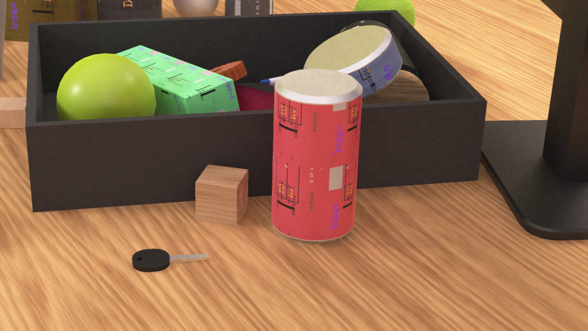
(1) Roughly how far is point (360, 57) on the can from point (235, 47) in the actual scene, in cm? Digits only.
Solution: 21.8
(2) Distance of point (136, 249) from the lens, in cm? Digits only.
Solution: 78.8
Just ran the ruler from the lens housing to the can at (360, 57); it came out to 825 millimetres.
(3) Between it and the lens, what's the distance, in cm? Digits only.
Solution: 82.5
